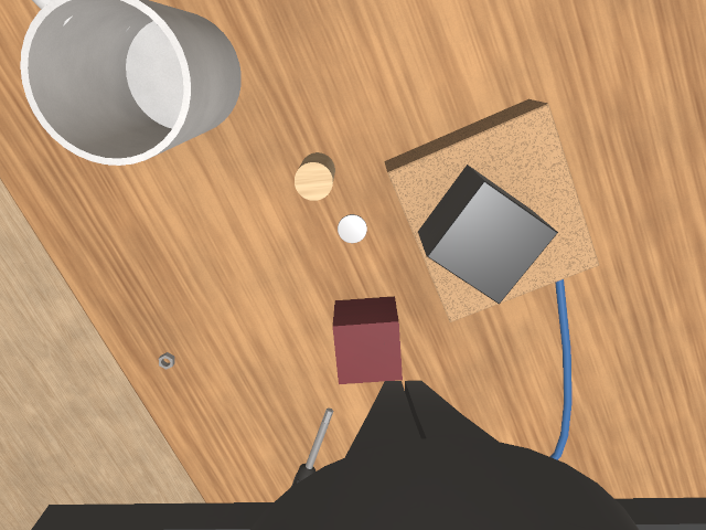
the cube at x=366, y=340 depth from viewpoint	35.7 cm
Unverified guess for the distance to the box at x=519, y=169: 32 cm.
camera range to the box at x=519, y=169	32.2 cm
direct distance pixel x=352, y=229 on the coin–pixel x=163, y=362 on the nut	16.4 cm
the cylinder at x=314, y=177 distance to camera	32.8 cm
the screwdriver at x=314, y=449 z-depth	42.1 cm
